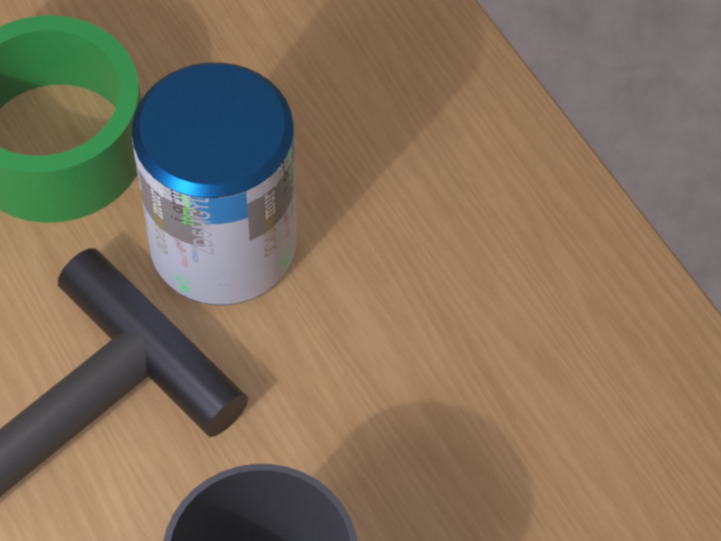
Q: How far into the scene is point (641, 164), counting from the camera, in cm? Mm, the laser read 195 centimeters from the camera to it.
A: 195cm
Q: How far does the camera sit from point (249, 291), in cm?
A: Around 95.4cm
